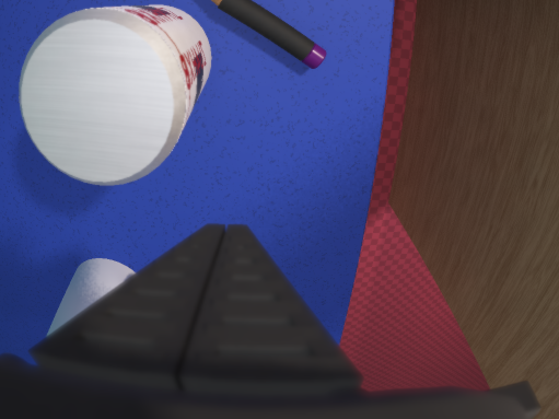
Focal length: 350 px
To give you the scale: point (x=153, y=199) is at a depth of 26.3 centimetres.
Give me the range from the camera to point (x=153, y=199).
26.3 centimetres.
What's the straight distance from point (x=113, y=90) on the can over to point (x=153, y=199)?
16 centimetres.
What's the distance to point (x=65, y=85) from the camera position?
10.8 centimetres.
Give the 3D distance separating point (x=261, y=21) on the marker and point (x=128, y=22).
10.6 centimetres.
